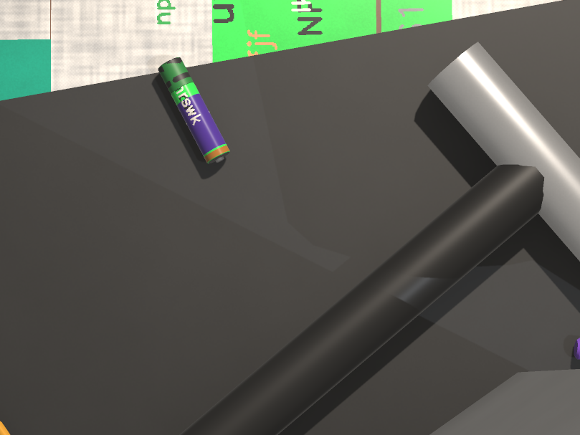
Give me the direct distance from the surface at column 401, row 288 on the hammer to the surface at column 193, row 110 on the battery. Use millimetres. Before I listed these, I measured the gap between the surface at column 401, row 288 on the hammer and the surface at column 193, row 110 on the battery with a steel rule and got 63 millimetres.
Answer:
63 millimetres.
